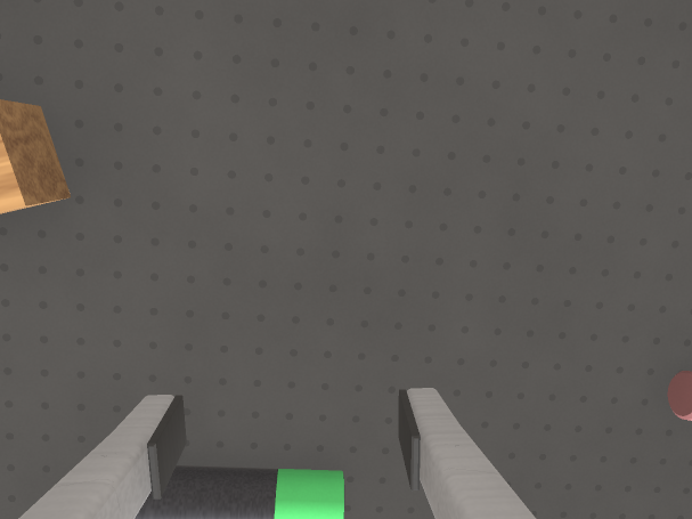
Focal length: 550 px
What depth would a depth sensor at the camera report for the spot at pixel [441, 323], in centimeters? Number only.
18.5
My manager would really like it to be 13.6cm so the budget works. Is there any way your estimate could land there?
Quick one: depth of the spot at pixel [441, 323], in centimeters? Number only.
18.5
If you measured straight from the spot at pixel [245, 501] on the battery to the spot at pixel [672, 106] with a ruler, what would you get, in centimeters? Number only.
18.3
